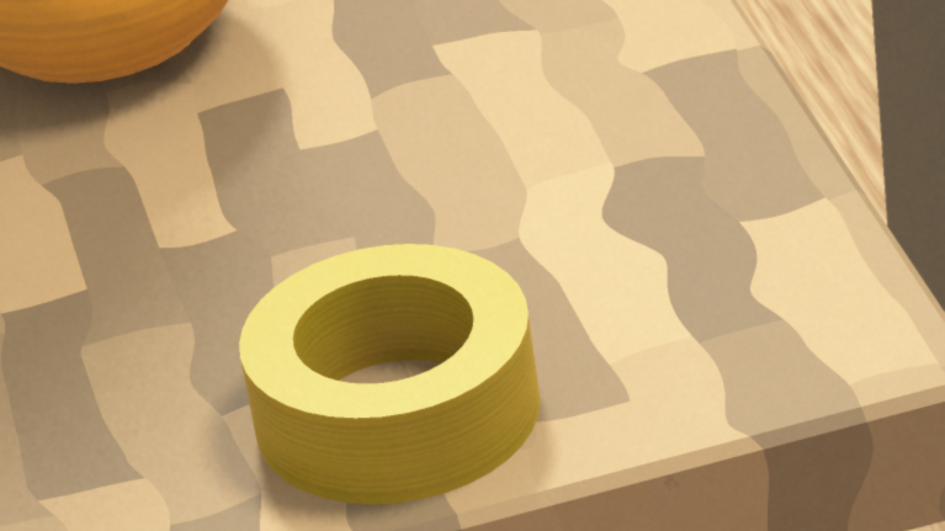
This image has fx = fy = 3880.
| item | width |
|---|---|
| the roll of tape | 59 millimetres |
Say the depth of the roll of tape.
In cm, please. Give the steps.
Actual size ≈ 5.9 cm (from the question)
Opposite edges: (247, 396), (532, 352)
Size in the image = sqrt((532 - 247)^2 + (396 - 352)^2) = 288 px
Depth = focal length * actual size / size in the image = 3880 * 5.9 / 288 = 79.5 cm
